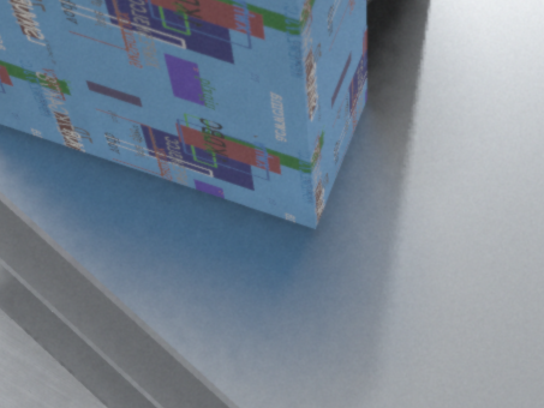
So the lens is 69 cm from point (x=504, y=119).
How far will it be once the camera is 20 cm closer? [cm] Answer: 49 cm
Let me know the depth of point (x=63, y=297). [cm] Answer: 83.1 cm
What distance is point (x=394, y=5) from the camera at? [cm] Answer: 71.1 cm
